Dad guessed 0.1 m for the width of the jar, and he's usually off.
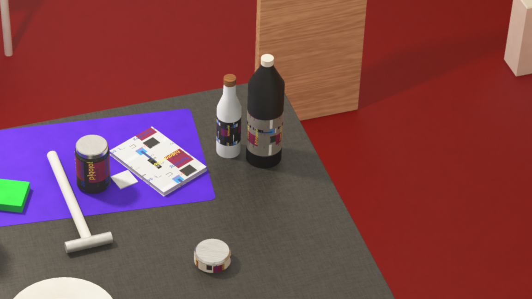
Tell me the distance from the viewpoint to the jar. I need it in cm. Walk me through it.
True span ≈ 8.1 cm
Endpoints: (75, 164), (109, 163)
Span in pixels = sqrt((109 - 75)^2 + (164 - 163)^2) = 34 px
Focal length ≈ 1720 px
Distance from the camera = focal length * true span / span in pixels = 1720 * 8.1 / 34 = 409.8 cm
